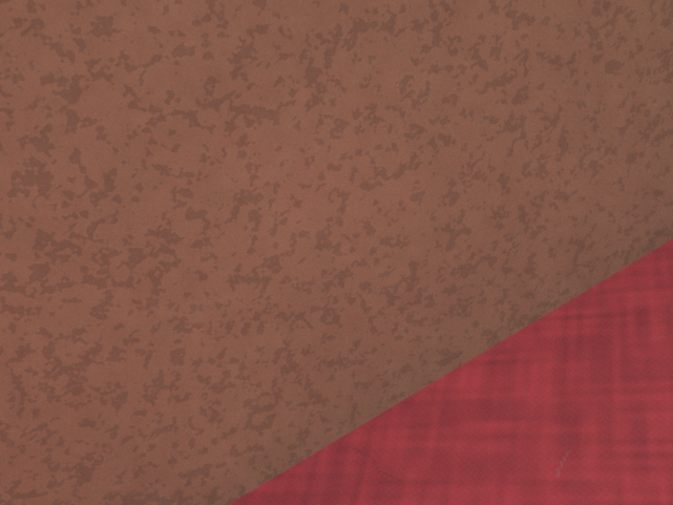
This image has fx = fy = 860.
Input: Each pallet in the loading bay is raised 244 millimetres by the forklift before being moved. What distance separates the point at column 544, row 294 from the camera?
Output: 201 millimetres
